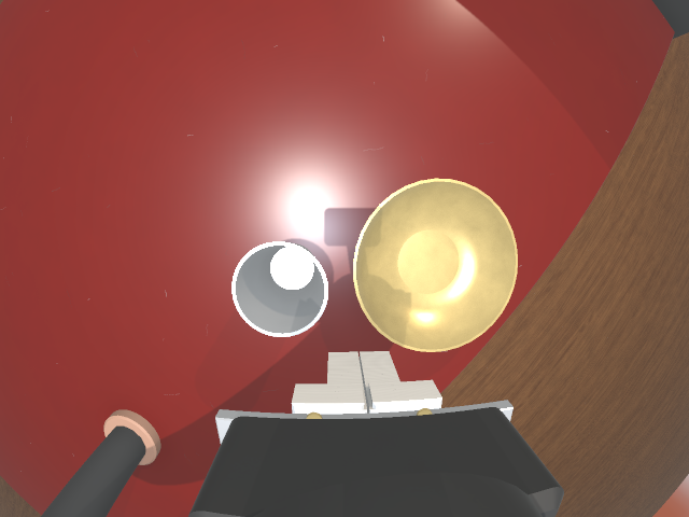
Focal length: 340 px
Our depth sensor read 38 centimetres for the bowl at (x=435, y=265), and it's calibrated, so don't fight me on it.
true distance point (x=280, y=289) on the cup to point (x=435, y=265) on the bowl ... 17.4 centimetres.
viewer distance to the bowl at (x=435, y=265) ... 38 centimetres.
